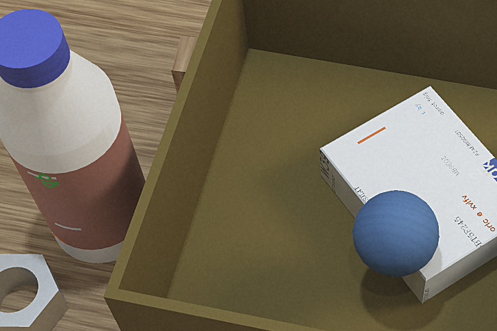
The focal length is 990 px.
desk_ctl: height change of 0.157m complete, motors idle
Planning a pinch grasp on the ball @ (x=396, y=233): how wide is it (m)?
Approximately 0.039m.
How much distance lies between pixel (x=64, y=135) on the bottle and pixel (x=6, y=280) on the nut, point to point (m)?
Approximately 0.112m.
